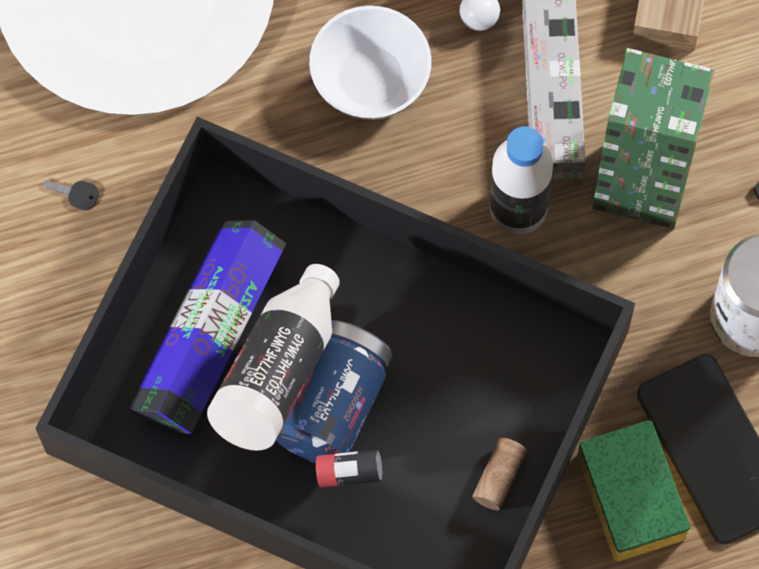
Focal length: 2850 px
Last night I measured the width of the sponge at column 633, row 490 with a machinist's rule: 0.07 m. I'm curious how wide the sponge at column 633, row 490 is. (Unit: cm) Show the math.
Actual size = 7.0 cm (from the question)
No estimate is needed, so the answer is 7.0 cm.
